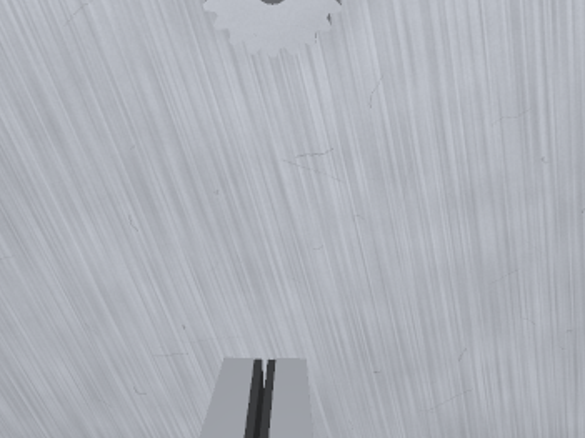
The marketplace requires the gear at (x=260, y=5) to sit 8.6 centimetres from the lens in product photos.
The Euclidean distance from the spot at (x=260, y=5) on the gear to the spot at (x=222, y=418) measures 11.2 centimetres.
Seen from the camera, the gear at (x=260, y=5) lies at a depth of 17 centimetres.
